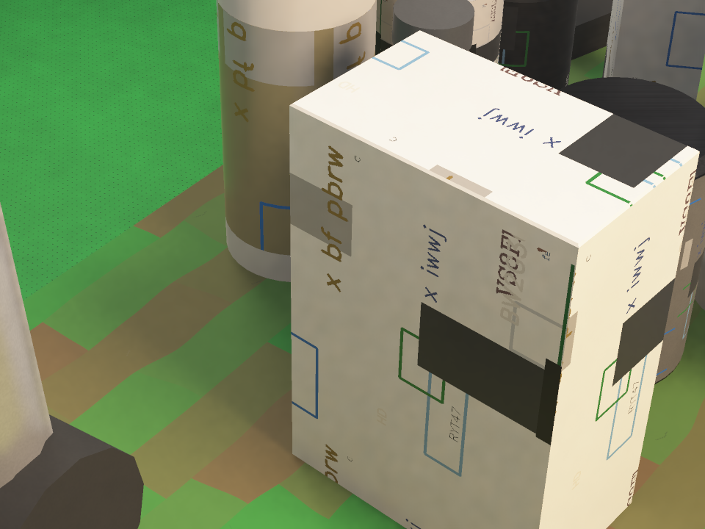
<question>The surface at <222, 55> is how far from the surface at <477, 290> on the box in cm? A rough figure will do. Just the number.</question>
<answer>20</answer>
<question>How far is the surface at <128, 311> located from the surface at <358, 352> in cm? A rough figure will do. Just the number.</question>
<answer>16</answer>
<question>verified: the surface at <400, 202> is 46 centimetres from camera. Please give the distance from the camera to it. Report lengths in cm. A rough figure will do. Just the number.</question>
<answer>46</answer>
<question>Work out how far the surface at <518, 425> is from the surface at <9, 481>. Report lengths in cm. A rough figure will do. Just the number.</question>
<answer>16</answer>
